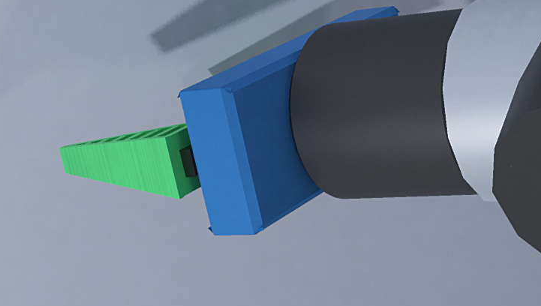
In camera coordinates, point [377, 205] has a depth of 811 millimetres.
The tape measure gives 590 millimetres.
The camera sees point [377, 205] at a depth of 590 millimetres.
